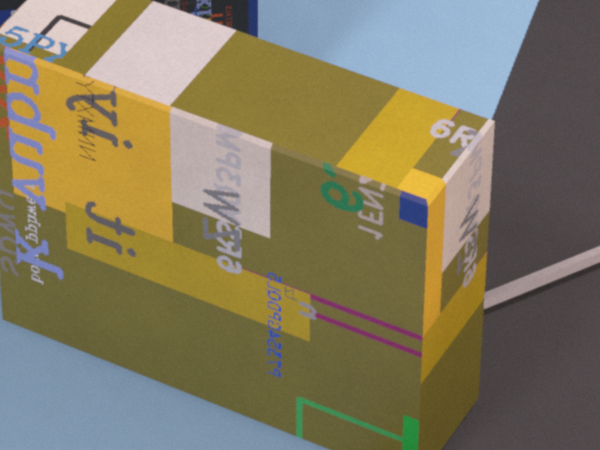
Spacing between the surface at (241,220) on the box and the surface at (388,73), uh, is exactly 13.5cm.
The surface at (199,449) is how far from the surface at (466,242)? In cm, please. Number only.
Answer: 7.9
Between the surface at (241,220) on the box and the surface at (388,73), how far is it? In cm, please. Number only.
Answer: 13.5
